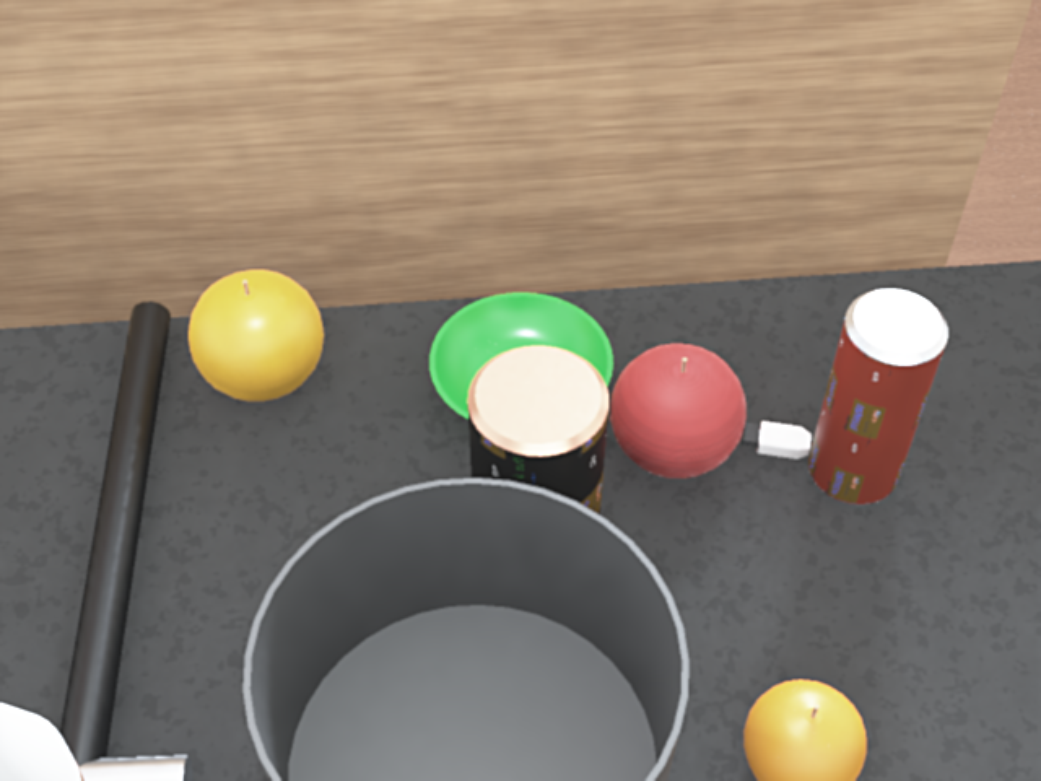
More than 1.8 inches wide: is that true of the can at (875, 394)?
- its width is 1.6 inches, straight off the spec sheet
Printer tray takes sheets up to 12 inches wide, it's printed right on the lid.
No.

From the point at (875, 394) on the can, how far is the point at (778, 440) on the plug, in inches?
3.3 inches.

